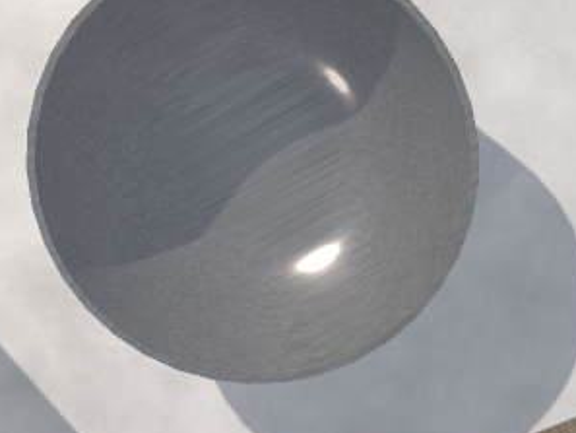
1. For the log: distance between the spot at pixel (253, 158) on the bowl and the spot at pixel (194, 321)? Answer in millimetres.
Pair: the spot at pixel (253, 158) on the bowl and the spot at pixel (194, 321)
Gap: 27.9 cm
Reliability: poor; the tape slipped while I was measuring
71 millimeters
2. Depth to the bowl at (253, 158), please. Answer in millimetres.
361 millimeters
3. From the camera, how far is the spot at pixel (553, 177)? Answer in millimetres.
364 millimeters
